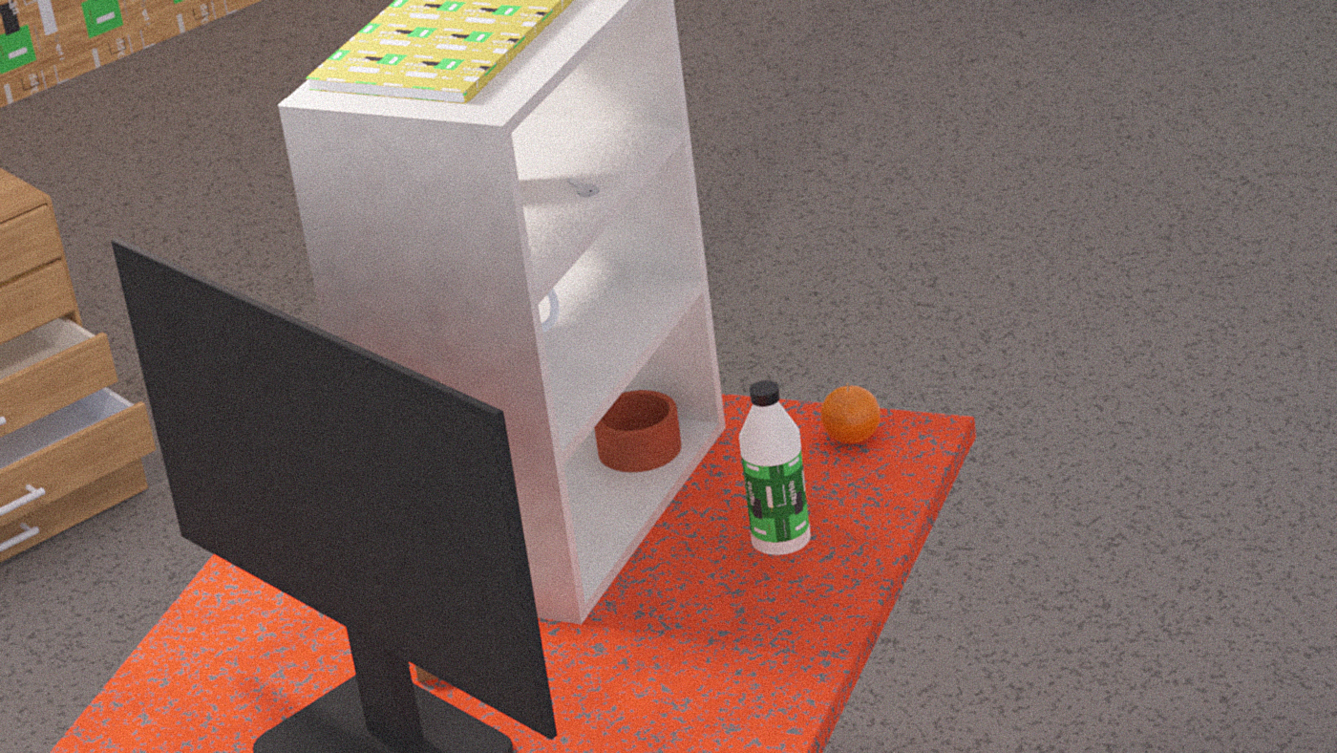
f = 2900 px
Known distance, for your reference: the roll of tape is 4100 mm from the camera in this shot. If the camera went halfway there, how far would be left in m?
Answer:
2.05
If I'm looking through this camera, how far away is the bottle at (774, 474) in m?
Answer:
3.88
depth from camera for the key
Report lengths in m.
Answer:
3.84
